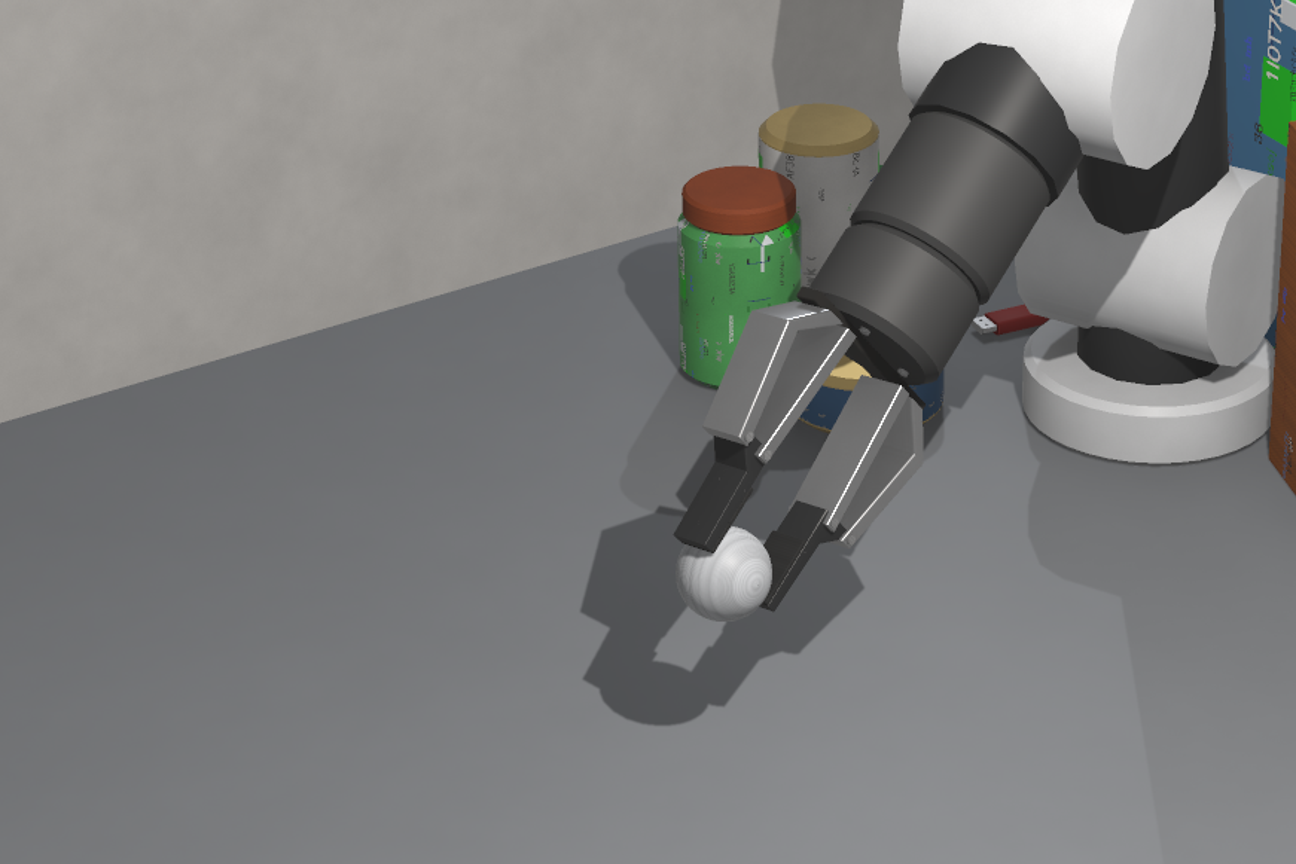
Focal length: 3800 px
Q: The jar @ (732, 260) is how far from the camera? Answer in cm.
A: 202 centimeters
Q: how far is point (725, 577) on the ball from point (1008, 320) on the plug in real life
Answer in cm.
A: 49 centimeters
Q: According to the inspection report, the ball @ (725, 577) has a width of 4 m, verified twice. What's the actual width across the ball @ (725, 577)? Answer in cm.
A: That 4 m doesn't fit this picture. I'd estimate 4 centimeters.
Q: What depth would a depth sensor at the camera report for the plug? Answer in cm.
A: 212 centimeters
